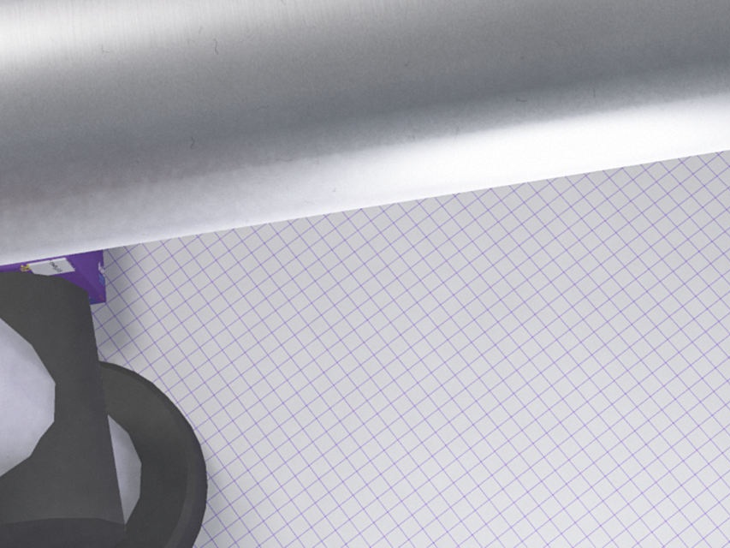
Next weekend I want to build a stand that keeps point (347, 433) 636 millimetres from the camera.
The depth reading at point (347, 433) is 809 millimetres.
